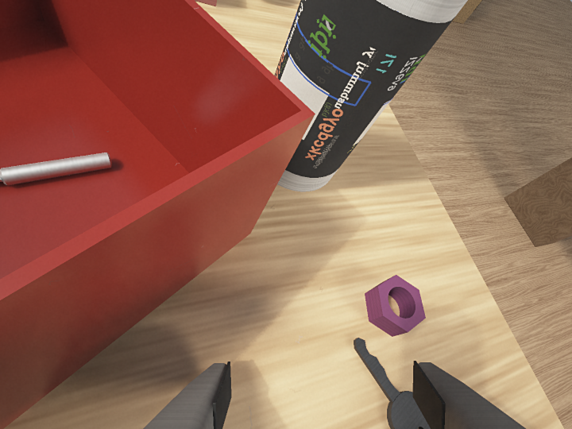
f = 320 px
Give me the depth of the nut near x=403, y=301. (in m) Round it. approx. 0.18 metres
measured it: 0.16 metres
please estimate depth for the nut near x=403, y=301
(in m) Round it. 0.16 metres
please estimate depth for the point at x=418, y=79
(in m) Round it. approx. 1.46 metres
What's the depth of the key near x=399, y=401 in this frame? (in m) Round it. approx. 0.14 metres
